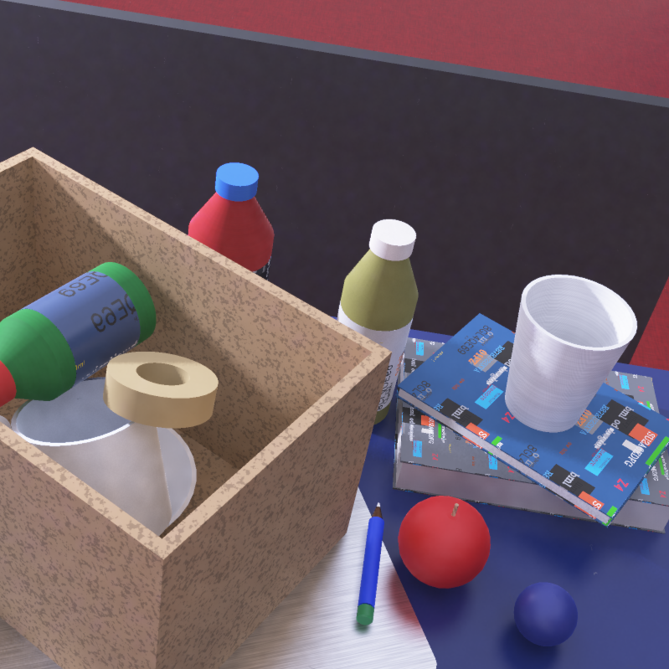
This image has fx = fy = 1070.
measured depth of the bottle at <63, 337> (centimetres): 63
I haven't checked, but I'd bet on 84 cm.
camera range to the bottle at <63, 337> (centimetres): 63
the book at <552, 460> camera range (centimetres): 76
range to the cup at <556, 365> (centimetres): 73
